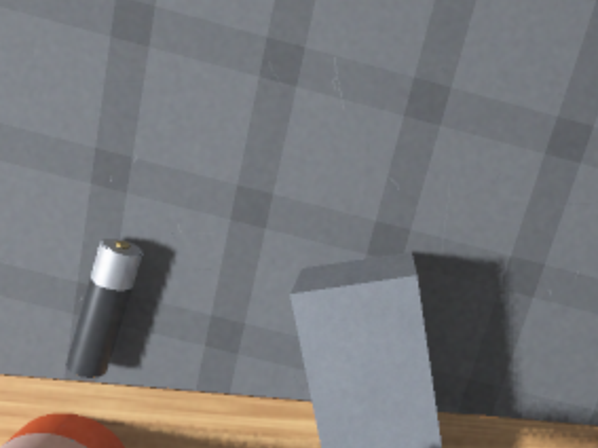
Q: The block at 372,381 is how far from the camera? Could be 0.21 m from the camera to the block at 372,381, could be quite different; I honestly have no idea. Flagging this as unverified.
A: 0.187 m.
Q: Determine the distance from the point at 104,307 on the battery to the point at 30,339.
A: 0.043 m.
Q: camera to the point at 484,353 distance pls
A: 0.213 m.
